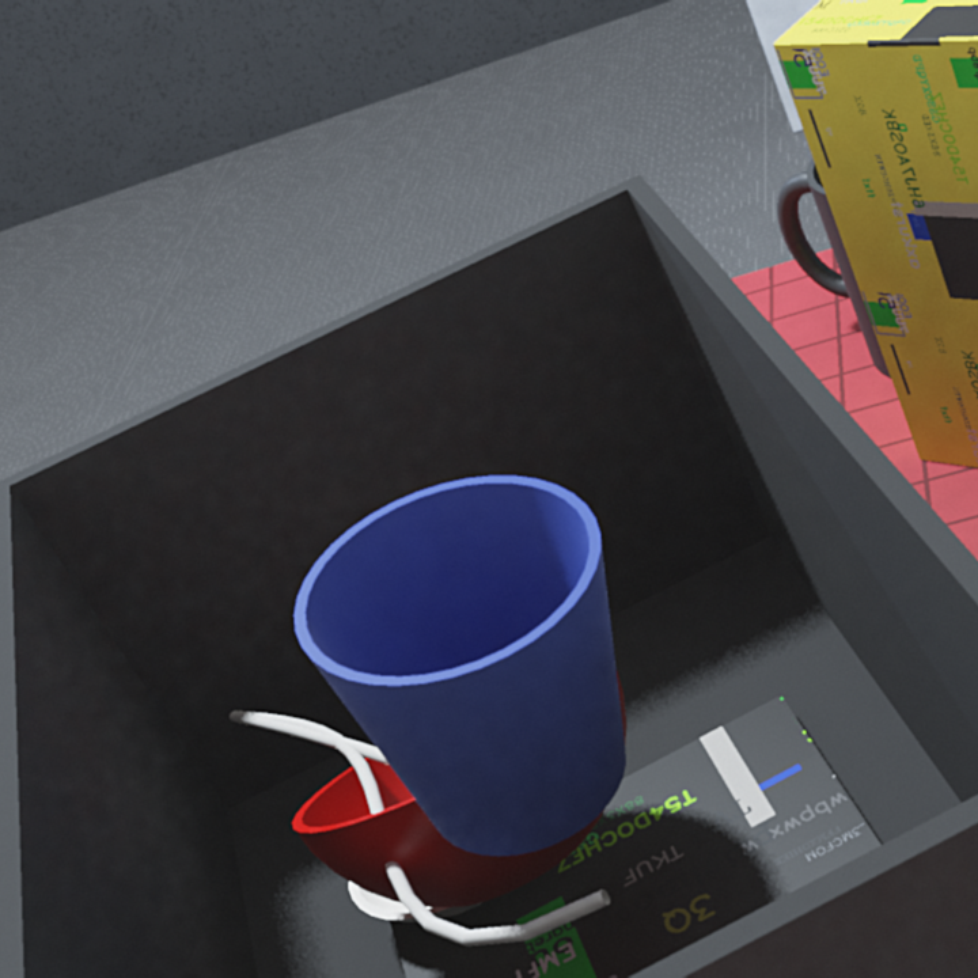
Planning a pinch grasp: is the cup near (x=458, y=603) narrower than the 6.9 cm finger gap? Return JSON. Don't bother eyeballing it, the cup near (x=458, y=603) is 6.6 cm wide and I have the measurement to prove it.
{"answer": true}
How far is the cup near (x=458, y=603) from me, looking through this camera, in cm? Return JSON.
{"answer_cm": 51.1}
